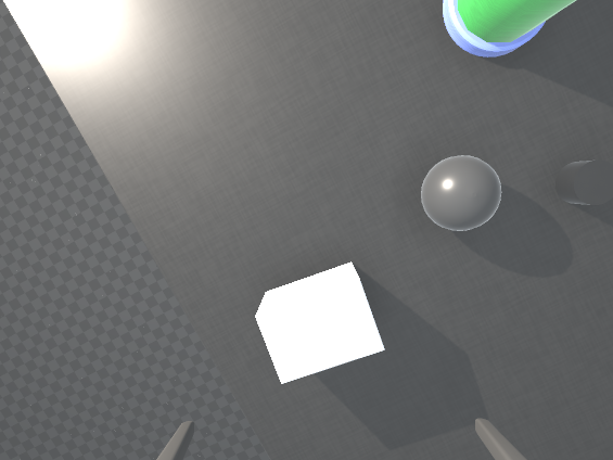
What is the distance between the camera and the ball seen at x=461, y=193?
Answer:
33.9 cm
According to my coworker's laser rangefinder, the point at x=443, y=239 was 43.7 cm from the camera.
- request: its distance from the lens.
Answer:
43.7 cm
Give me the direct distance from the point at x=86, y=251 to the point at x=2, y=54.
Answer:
64.5 cm
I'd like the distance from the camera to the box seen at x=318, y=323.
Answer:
36.2 cm
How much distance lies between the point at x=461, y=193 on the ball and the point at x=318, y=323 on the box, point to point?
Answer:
16.9 cm
